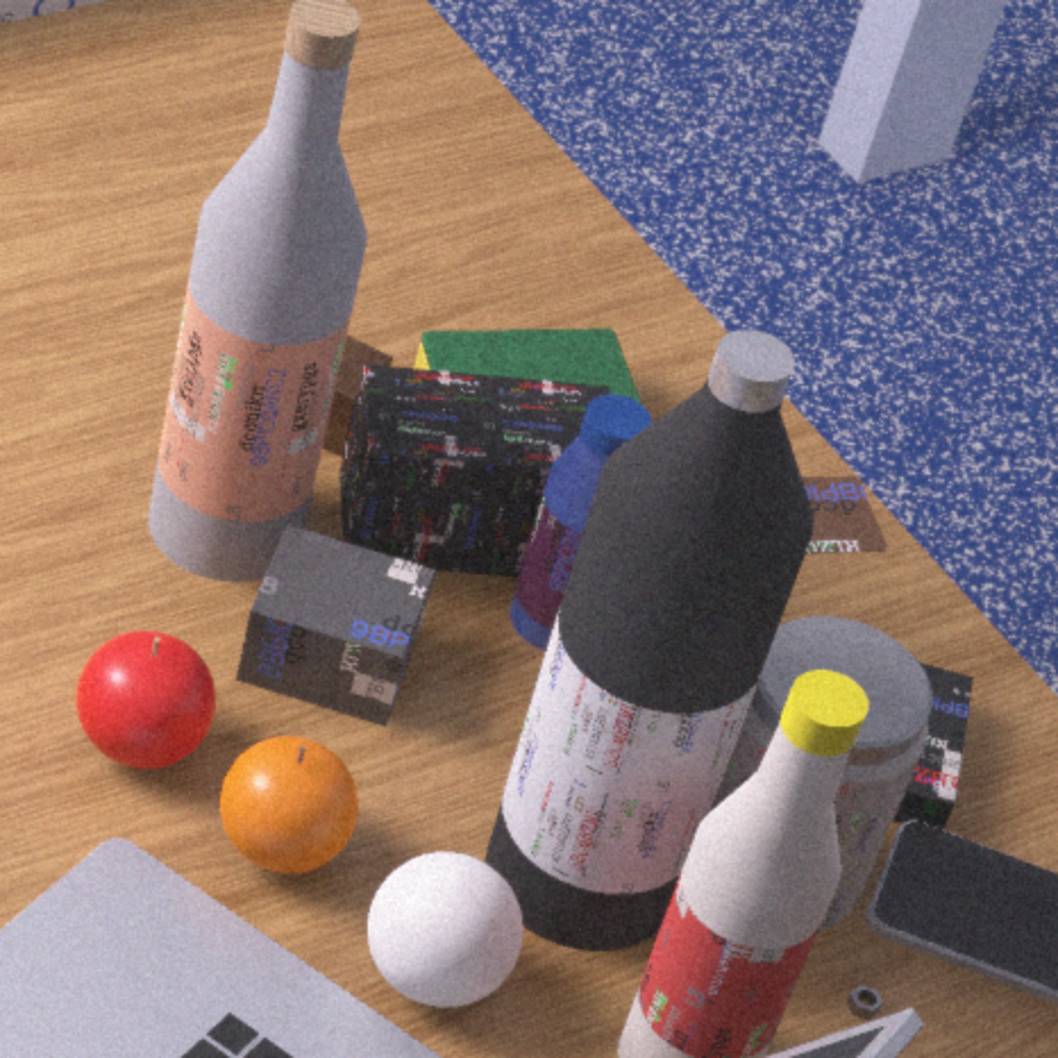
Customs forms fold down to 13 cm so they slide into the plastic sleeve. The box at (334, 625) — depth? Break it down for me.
Physical span ≈ 7.6 cm
Opposite edges: (256, 600), (414, 649)
Span in pixels = √((414 - 256)² + (649 - 600)²) = 165 px
Focal length ≈ 3480 px
Distance = focal length × physical span / span in pixels = 3480 × 7.6 / 165 = 160.3 cm
